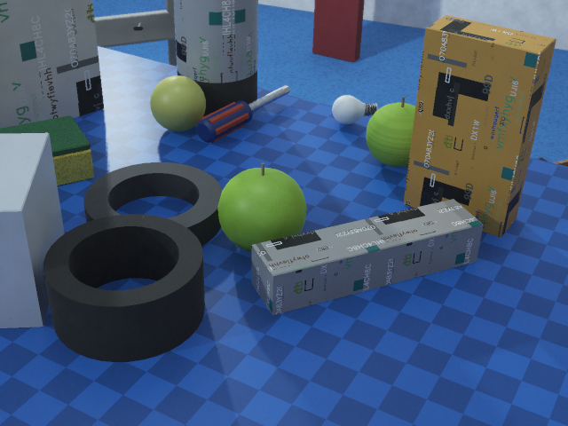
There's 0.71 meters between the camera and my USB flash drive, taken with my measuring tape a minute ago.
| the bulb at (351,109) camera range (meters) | 0.816 |
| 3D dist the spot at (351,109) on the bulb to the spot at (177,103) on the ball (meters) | 0.181 |
